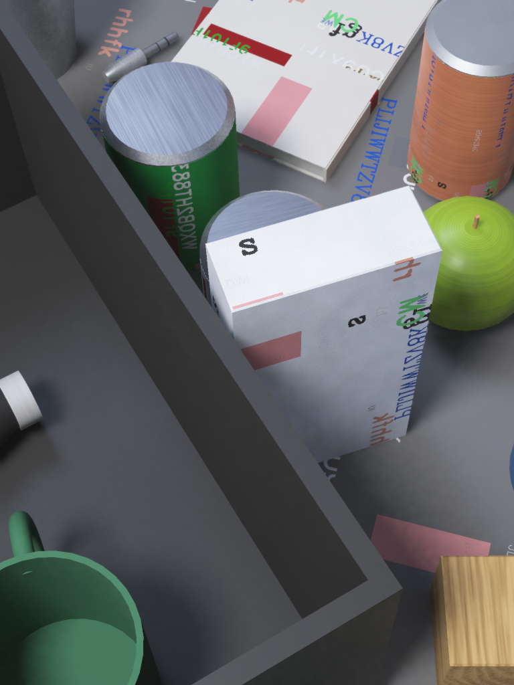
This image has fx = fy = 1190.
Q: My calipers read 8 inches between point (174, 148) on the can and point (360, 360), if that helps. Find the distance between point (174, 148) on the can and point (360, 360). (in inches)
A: It comes to 8 inches.
